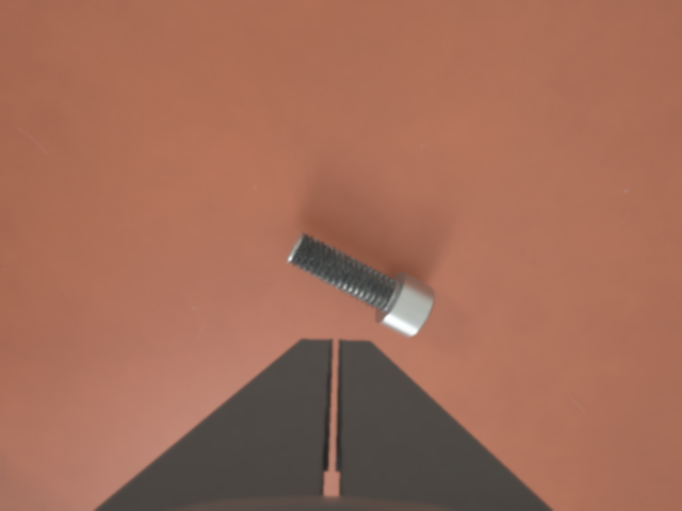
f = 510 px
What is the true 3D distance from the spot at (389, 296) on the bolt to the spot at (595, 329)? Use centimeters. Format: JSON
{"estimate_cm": 10.3}
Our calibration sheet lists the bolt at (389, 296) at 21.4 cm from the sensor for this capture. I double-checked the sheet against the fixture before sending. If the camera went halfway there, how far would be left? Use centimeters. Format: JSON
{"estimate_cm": 10.7}
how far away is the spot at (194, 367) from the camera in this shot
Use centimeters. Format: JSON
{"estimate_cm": 25.2}
